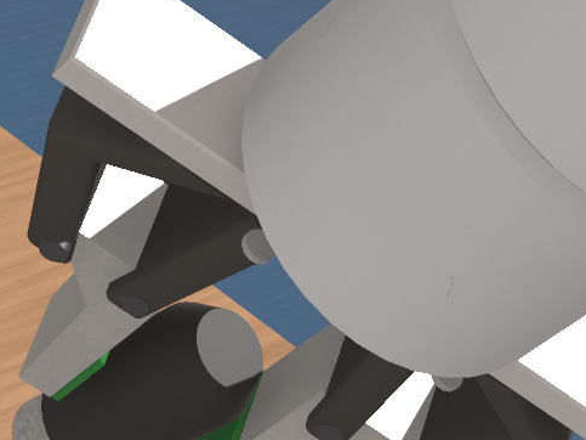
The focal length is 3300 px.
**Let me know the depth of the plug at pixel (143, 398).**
516 mm

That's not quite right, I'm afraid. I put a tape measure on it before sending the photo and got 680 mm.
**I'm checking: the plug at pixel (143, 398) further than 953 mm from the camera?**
no

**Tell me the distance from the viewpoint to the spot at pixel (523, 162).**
561 mm

